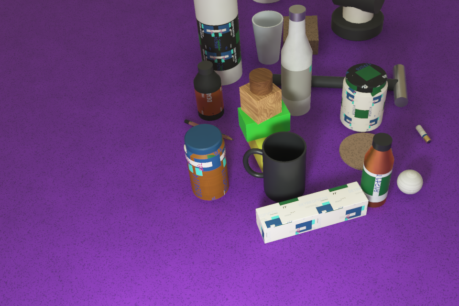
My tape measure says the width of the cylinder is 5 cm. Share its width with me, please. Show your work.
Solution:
Actual size = 5.0 cm (your figure)
No estimate is needed, so the answer is 5.0 cm.
